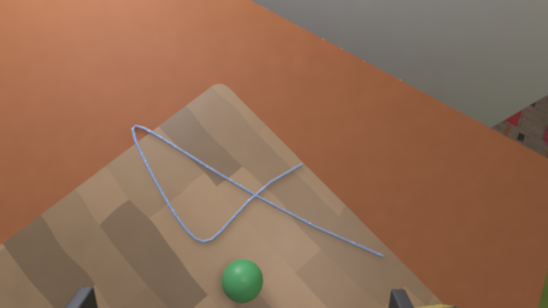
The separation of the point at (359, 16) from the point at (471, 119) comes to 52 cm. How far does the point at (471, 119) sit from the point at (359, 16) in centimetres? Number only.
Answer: 52
